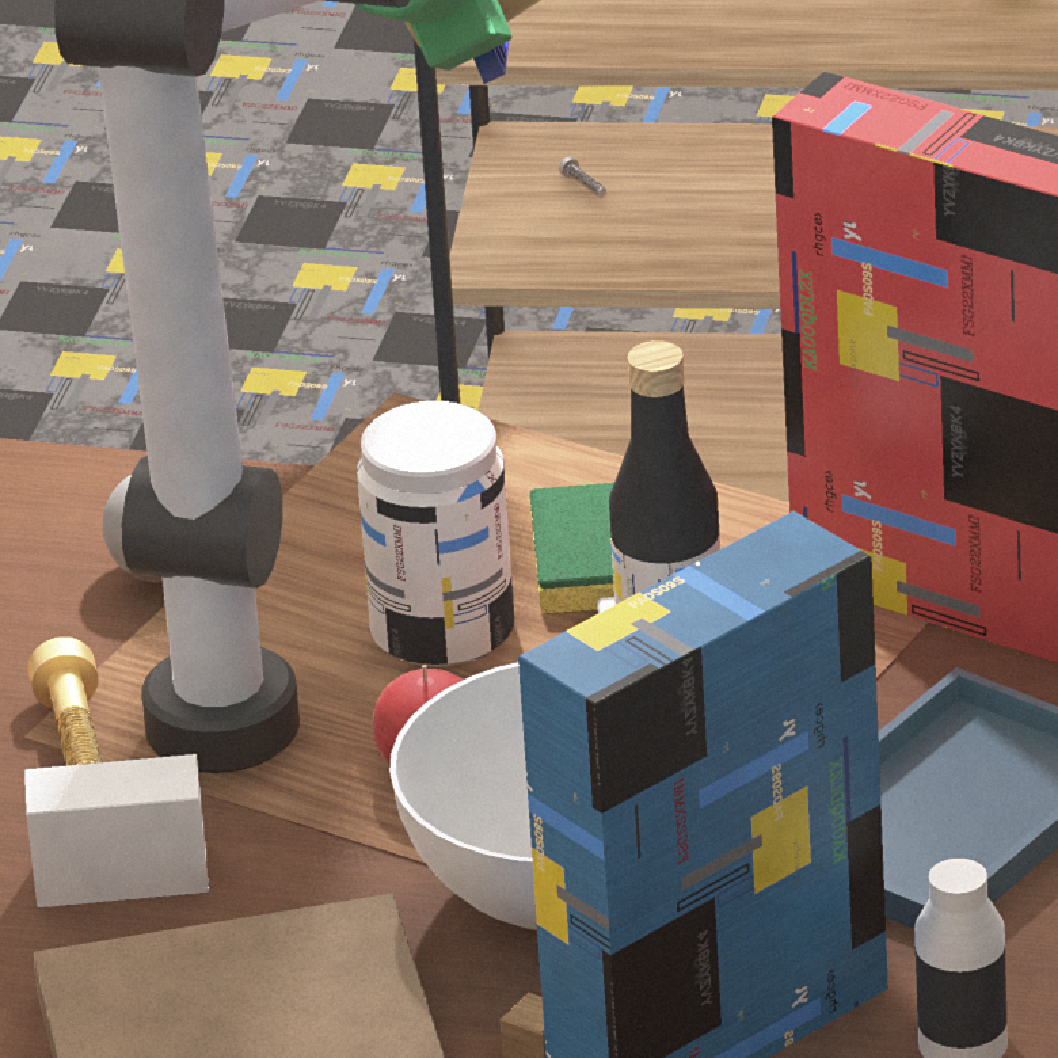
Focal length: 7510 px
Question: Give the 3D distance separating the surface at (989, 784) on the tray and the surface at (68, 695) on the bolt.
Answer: 0.52 m

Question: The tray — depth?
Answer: 4.12 m

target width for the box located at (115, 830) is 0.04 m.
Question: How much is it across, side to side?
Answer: 0.09 m

